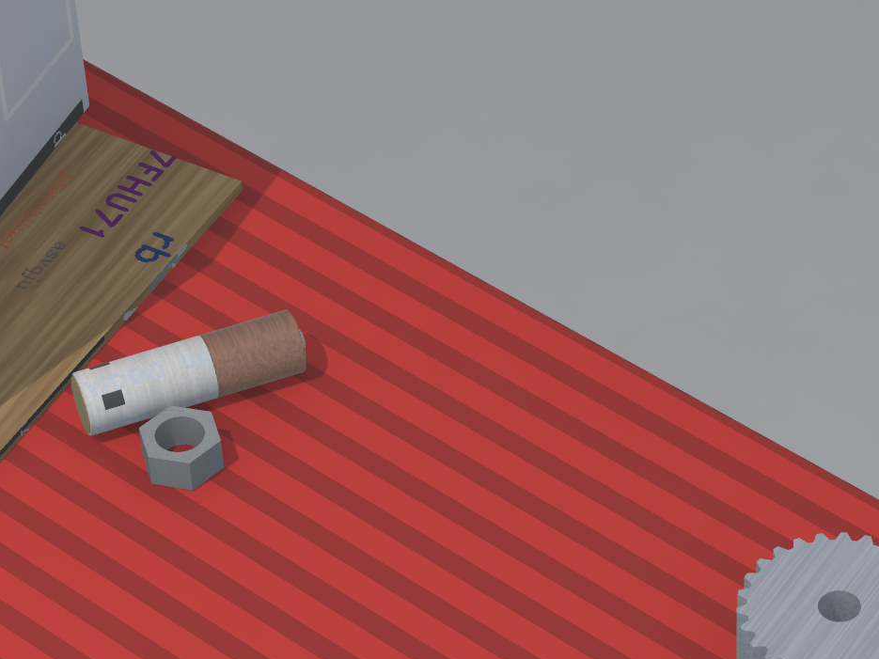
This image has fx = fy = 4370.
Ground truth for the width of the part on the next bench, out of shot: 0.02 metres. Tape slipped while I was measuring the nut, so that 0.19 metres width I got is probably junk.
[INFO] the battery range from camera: 0.947 metres
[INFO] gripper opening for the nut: 0.017 metres
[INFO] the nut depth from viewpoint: 0.946 metres
